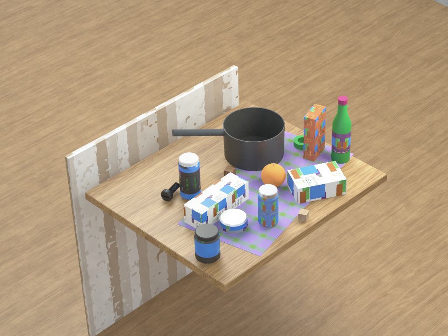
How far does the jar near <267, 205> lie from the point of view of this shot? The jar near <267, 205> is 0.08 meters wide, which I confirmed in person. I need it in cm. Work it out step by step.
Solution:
True size = 8.0 cm (as stated)
Opposite edges: (257, 205), (278, 205)
Size in pixels = 278 - 257 = 21 px
Focal length ≈ 1170 px
Distance from the camera = focal length * true size / size in pixels = 1170 * 8.0 / 21 = 445.7 cm
